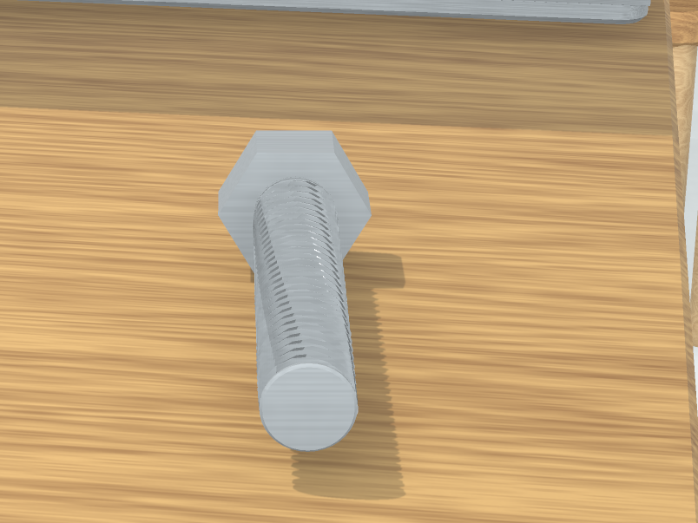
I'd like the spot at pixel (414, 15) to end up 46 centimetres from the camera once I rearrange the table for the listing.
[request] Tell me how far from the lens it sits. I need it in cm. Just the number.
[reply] 76.4
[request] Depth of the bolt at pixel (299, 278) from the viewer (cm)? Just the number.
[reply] 50
